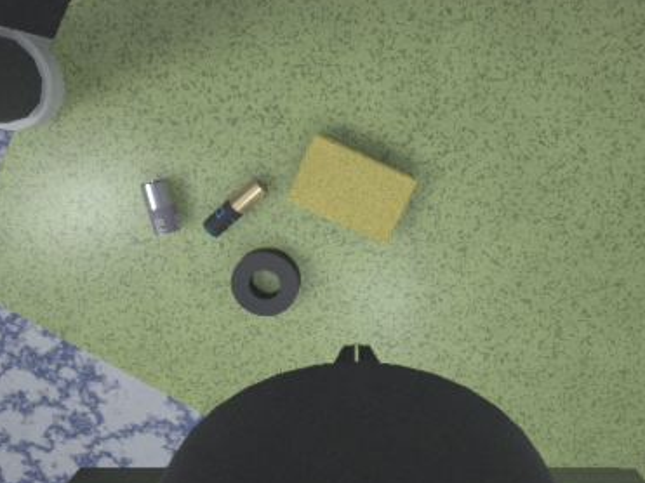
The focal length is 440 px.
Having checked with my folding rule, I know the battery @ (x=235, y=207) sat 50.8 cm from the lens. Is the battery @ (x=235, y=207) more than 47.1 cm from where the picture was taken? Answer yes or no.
yes

